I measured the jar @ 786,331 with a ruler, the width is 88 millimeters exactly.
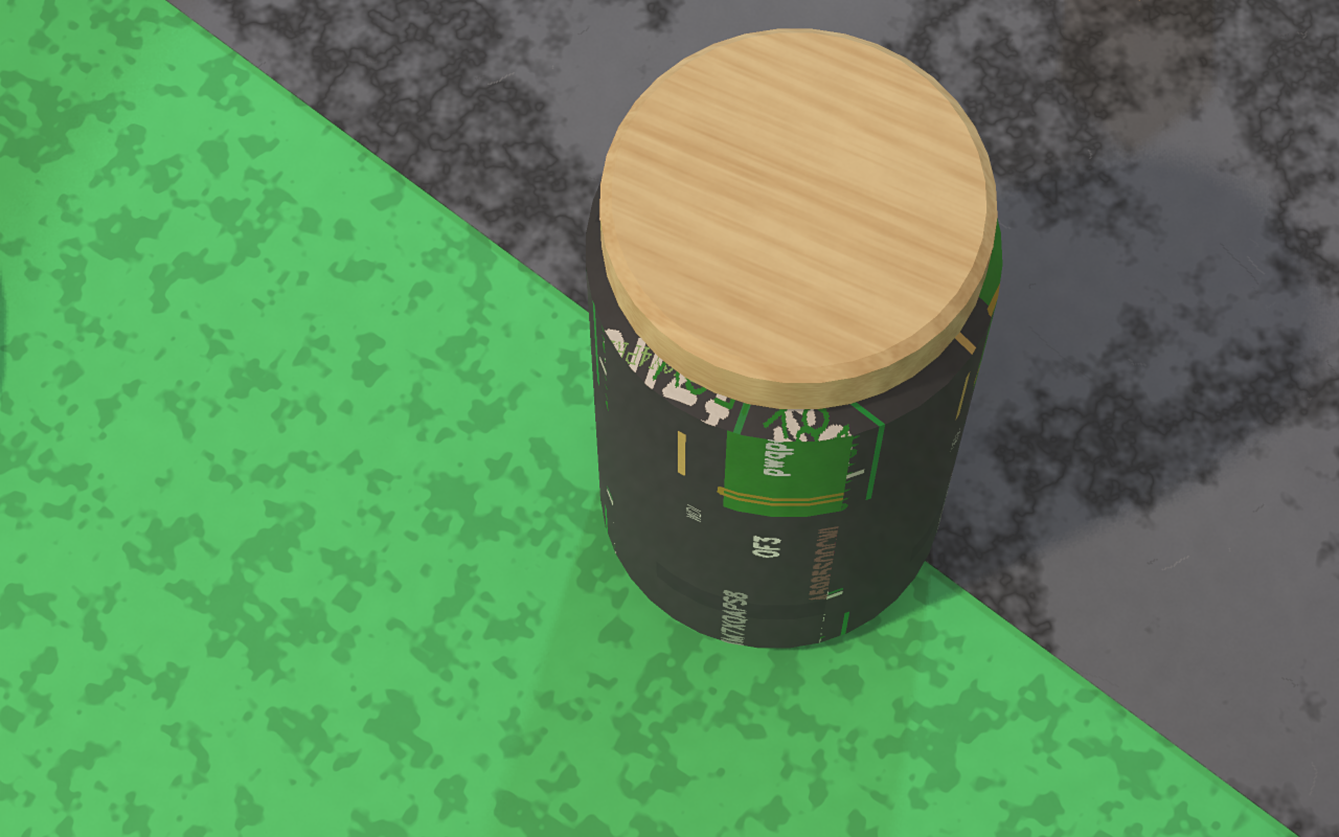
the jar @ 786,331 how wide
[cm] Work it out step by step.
Real size ≈ 8.8 cm (from the question)
No estimate is needed, so the answer is 8.8 cm.
